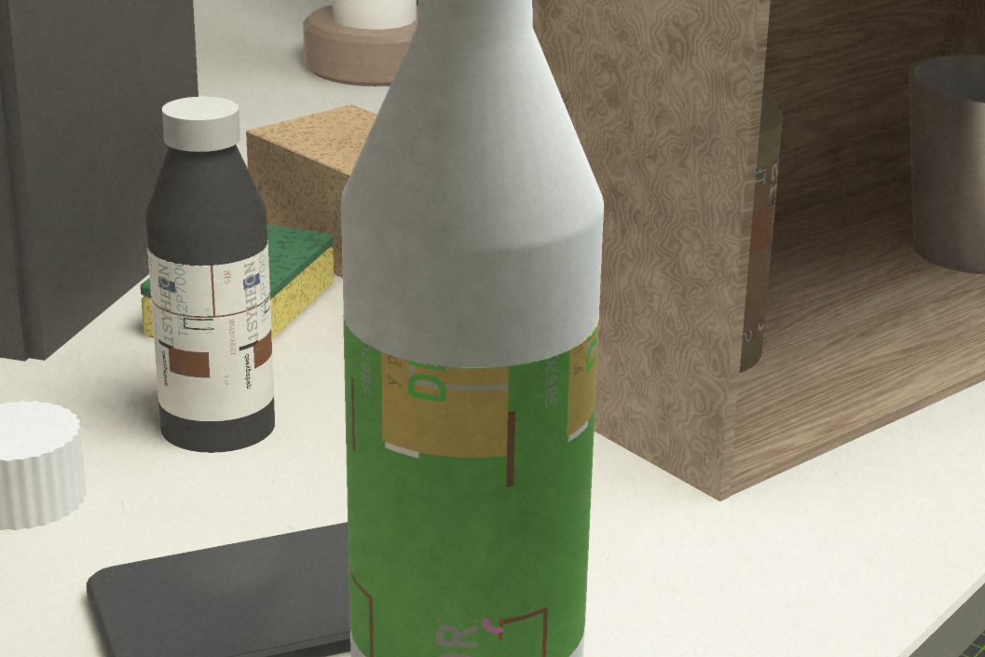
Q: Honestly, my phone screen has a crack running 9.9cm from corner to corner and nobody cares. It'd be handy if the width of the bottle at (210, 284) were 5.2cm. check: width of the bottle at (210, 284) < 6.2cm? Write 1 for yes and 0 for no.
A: 1
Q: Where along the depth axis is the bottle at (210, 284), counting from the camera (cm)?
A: 72.5cm
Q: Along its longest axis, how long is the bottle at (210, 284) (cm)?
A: 14.9cm
